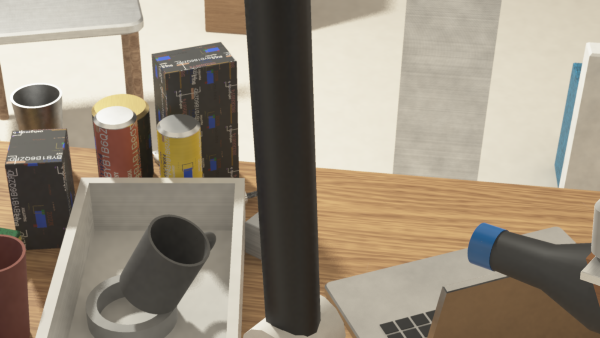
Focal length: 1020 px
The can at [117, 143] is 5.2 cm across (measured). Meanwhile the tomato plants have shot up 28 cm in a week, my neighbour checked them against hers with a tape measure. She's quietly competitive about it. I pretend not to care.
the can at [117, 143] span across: 5.2 cm
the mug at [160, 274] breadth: 6.9 cm
